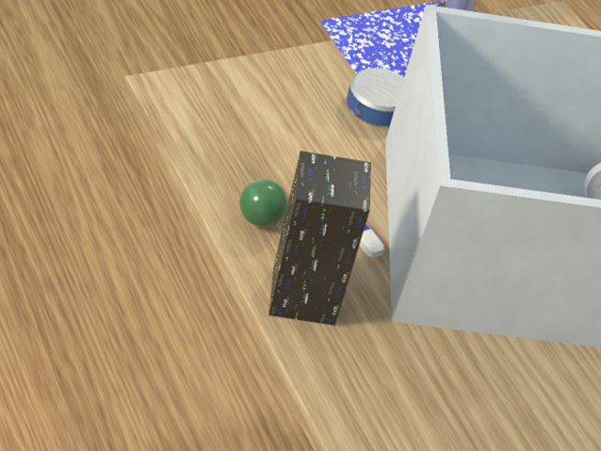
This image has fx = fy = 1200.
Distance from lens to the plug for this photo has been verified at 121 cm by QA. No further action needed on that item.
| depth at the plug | 121 cm |
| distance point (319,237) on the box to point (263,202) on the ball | 14 cm |
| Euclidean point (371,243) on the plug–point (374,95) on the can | 21 cm |
